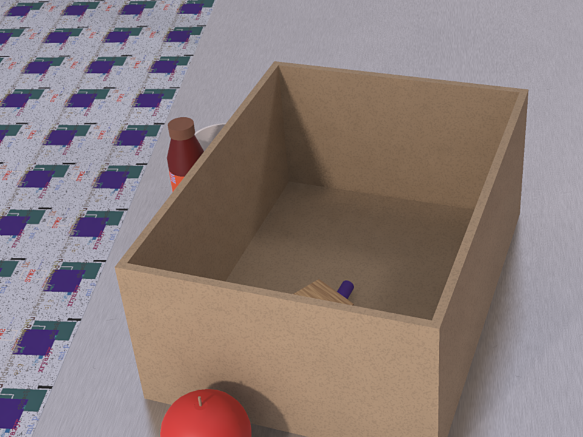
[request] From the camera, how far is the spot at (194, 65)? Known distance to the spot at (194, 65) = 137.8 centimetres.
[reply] That's 137.8 centimetres.
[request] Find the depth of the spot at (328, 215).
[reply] 108.3 centimetres.
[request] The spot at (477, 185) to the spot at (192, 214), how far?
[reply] Straight line: 31.2 centimetres.
